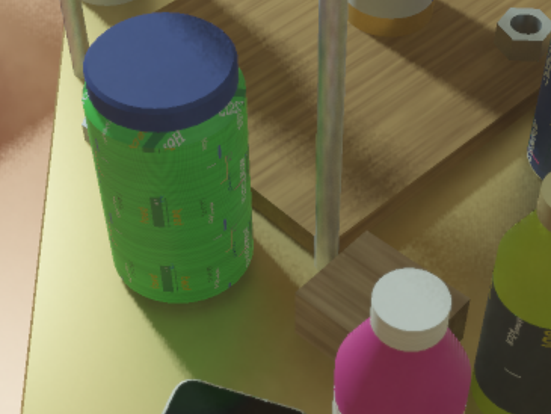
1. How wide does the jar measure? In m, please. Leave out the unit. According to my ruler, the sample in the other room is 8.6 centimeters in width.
0.076
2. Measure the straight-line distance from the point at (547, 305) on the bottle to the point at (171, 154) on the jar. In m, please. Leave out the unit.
0.184
